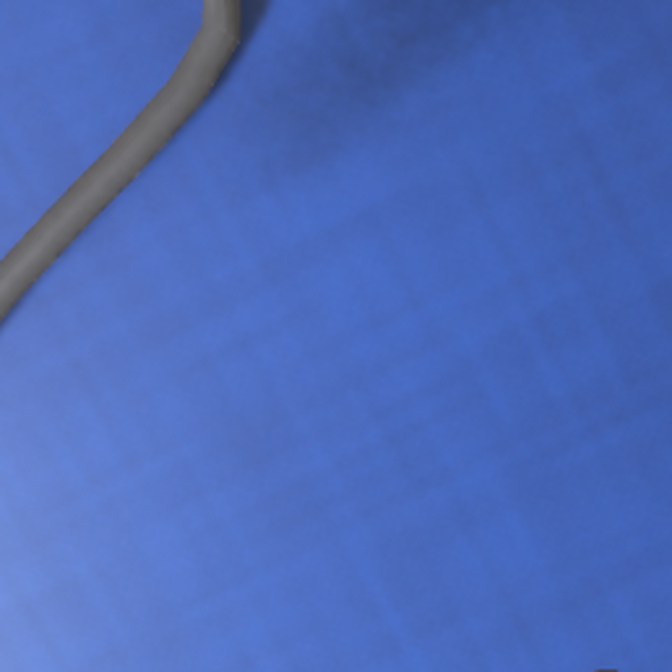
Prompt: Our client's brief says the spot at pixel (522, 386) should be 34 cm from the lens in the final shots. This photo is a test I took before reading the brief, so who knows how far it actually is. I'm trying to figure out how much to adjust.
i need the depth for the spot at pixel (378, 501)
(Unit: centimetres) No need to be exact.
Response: 23

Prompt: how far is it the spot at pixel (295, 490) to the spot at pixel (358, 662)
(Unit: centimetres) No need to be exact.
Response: 3

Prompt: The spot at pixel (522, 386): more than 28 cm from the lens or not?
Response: Nope

